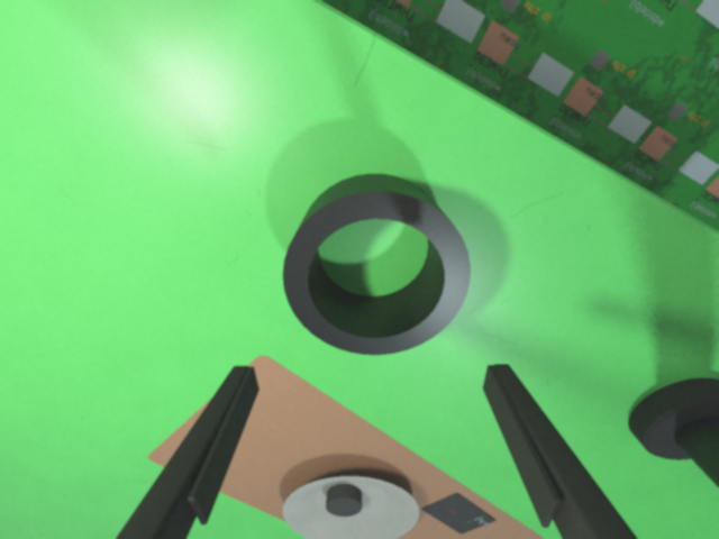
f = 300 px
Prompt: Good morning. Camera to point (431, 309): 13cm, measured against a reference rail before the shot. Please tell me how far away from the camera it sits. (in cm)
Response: 13

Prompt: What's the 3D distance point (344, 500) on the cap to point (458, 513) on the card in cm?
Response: 11

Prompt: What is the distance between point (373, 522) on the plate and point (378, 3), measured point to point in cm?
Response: 74

